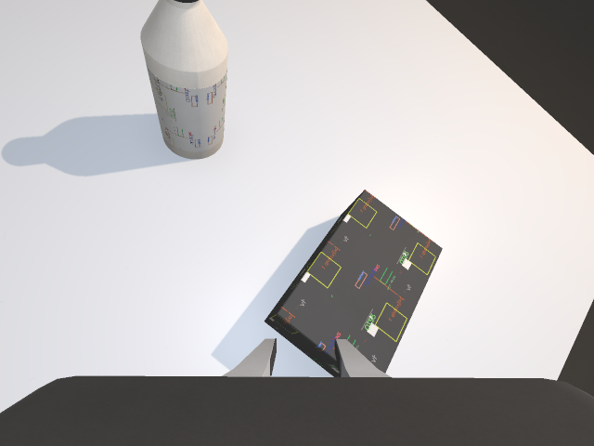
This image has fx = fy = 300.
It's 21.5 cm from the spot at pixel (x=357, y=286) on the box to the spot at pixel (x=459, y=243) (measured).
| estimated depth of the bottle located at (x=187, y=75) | 24.5 cm |
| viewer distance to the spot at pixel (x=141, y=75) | 37.8 cm |
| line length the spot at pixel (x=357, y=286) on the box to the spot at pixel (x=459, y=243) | 21.5 cm |
